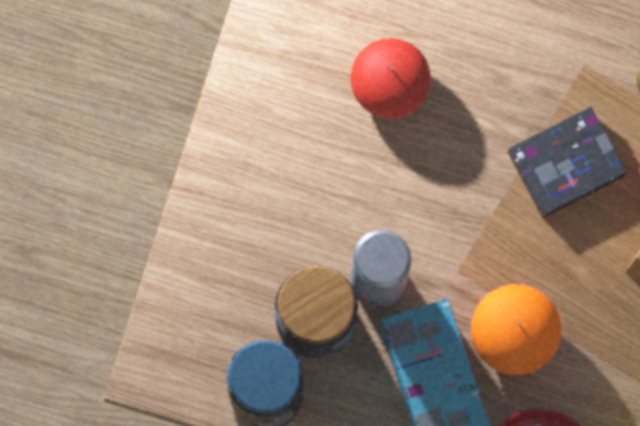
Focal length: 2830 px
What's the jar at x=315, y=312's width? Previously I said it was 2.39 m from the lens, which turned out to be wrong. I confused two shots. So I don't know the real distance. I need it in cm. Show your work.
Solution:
Distance ≈ 258.3 cm
Endpoints: (276, 311), (357, 311)
Span in the image = 357 − 276 = 81 px
Real span = distance × span in the image ÷ focal length = 258.3 × 81 ÷ 2830 = 7.4 cm
